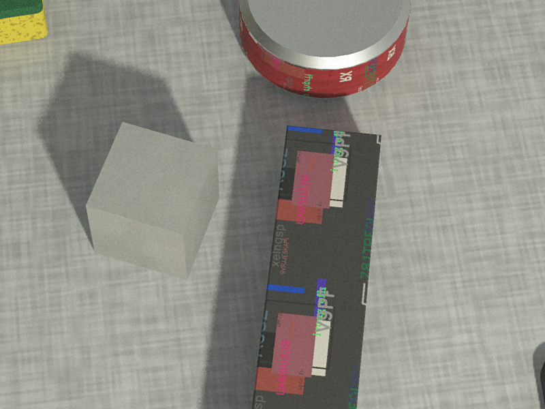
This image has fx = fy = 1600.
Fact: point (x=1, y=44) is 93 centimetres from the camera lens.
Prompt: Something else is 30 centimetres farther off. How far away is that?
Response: That comes to 123 centimetres.

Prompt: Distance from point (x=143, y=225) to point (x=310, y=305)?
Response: Straight line: 10 centimetres.

